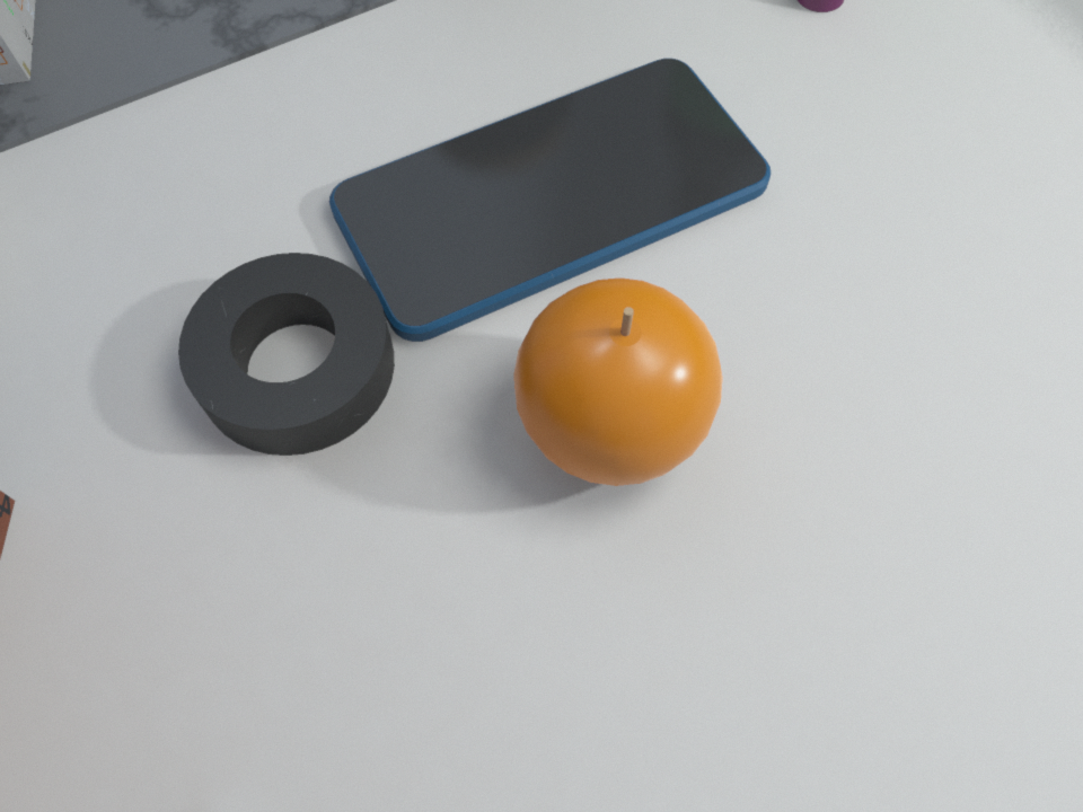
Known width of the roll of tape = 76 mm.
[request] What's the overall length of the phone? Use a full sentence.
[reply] The longest visible dimension of the phone is 181 mm.
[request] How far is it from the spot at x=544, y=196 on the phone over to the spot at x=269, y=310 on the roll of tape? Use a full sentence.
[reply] The 3D distance between the spot at x=544, y=196 on the phone and the spot at x=269, y=310 on the roll of tape comes to 125 mm.
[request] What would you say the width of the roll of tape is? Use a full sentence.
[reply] Edge to edge, the roll of tape spans 76 mm.
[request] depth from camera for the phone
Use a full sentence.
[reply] Relative to the camera, the phone sits at a depth of 394 mm.
